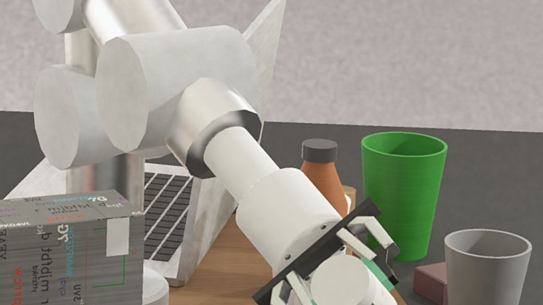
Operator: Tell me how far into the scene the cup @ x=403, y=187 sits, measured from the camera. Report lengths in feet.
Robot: 6.8
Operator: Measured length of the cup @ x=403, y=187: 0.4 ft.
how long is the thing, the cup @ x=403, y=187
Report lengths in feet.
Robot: 0.4
